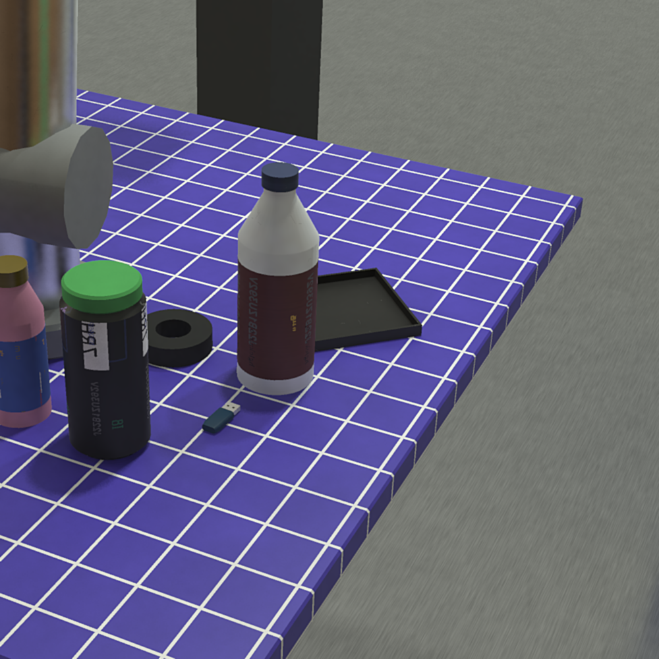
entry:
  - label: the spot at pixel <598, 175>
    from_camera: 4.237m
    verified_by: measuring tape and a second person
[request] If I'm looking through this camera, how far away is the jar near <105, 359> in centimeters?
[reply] 108.3
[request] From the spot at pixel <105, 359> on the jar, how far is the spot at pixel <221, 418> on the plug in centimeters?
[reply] 14.9
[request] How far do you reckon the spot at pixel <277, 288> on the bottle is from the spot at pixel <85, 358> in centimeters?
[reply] 19.3
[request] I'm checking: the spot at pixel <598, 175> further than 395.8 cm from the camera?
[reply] Yes.
